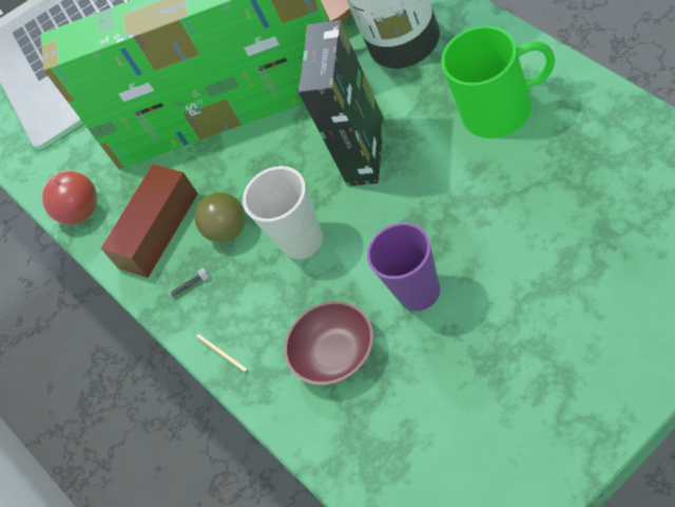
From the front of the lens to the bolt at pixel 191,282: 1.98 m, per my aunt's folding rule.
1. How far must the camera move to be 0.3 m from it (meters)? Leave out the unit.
1.68
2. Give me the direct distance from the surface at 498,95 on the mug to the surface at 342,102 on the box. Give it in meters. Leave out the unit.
0.23
